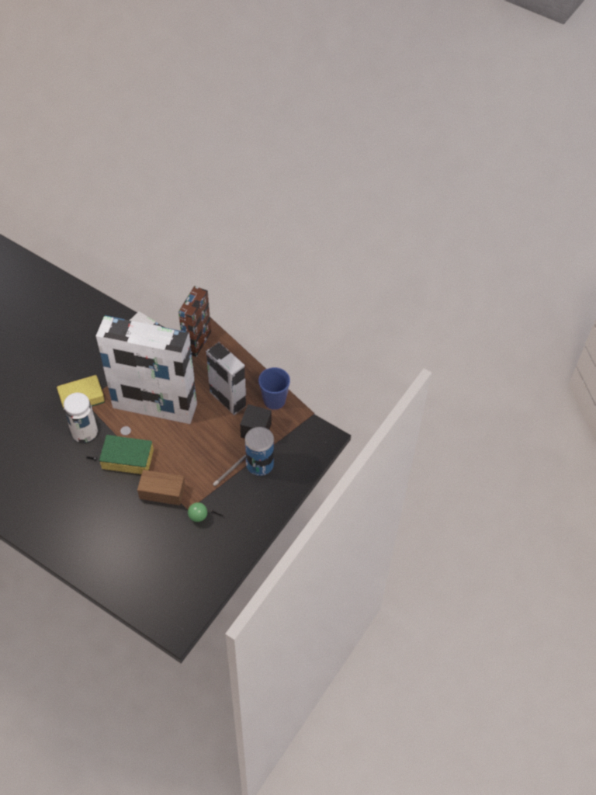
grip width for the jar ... 6 centimetres
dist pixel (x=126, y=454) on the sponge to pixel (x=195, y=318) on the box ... 38 centimetres
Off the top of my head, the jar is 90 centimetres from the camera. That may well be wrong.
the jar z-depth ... 248 centimetres
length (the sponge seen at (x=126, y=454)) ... 12 centimetres
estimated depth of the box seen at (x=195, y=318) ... 261 centimetres
